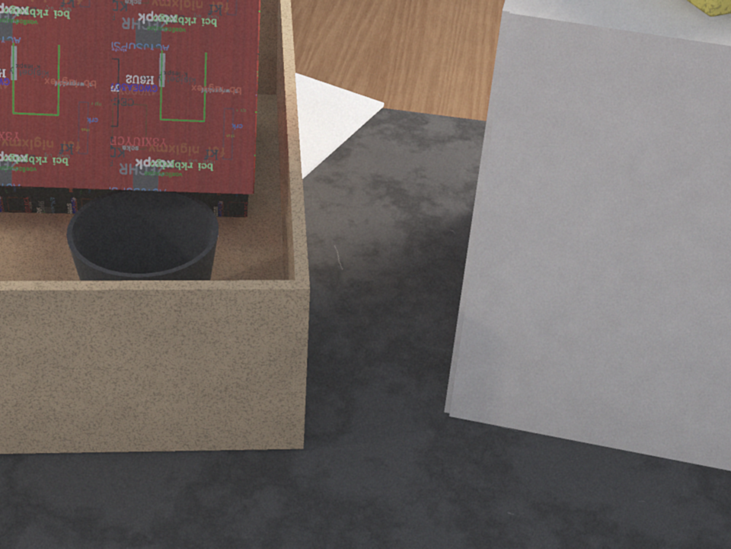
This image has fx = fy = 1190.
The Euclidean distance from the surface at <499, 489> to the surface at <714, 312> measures 0.16 m.
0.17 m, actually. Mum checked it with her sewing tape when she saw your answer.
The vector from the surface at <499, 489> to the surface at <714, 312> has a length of 0.17 m.
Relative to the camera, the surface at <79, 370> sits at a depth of 0.69 m.
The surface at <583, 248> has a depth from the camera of 0.68 m.
